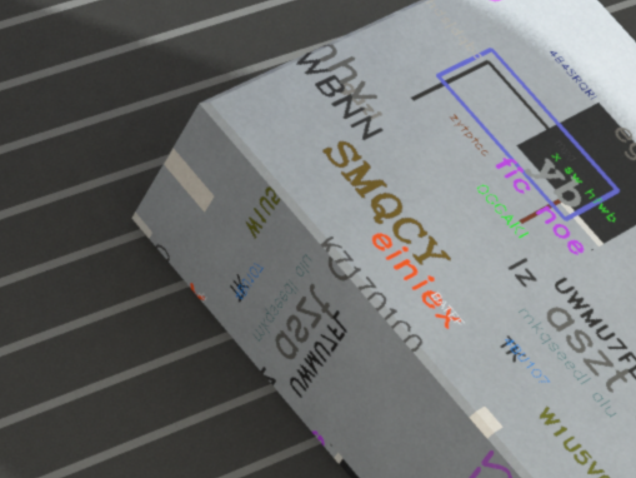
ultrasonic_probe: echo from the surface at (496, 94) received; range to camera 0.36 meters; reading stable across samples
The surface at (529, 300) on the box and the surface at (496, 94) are 0.03 meters apart.
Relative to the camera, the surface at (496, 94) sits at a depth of 0.36 meters.
